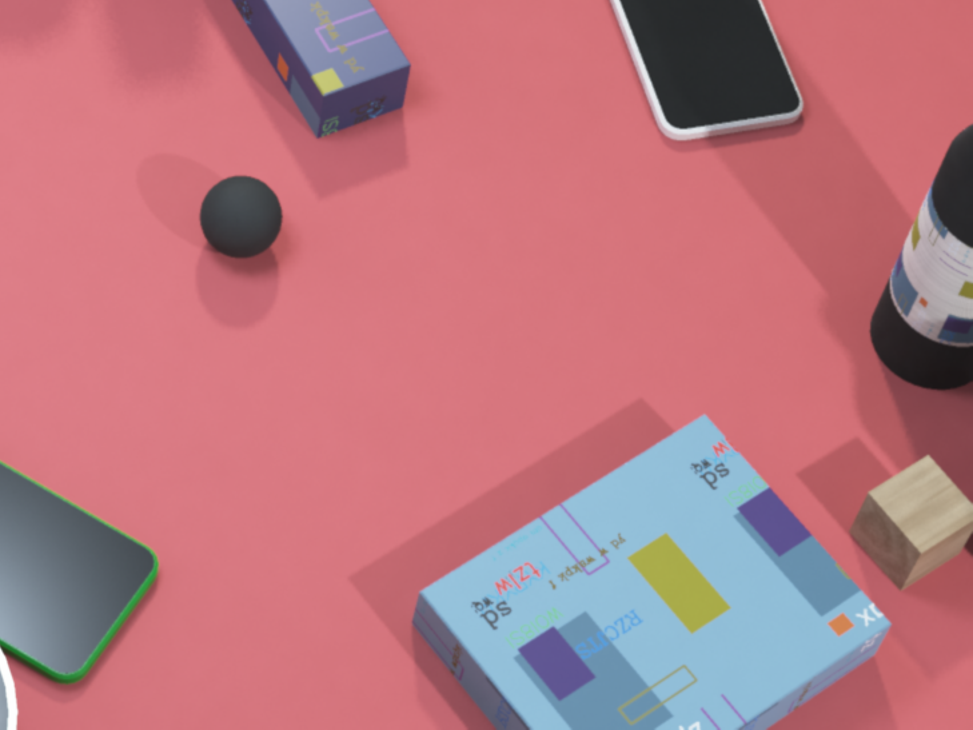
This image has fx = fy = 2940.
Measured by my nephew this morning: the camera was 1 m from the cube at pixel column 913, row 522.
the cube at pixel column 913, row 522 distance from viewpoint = 1 m
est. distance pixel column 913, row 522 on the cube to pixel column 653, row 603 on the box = 0.1 m
